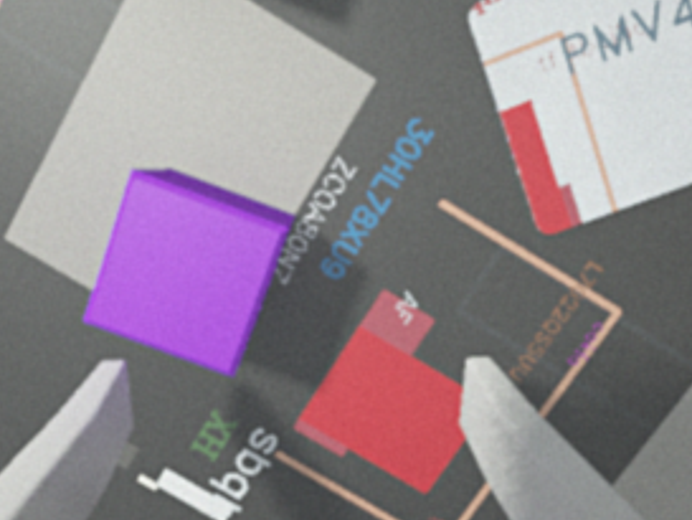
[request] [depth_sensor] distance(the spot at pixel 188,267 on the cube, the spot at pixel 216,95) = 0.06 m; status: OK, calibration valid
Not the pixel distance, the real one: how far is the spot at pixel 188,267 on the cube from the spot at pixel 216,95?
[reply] 0.06 m
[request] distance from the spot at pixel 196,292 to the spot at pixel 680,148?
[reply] 0.14 m
